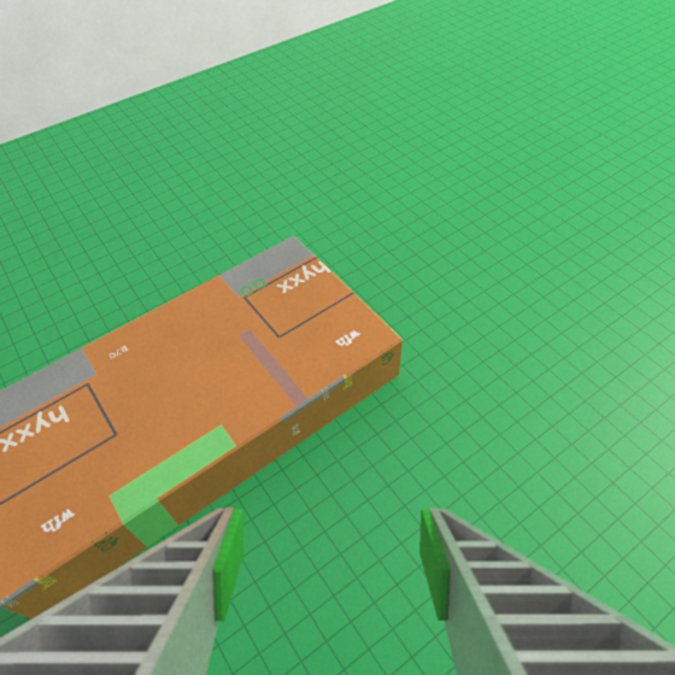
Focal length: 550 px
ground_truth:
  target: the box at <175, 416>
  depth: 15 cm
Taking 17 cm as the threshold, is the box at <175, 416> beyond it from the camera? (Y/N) N
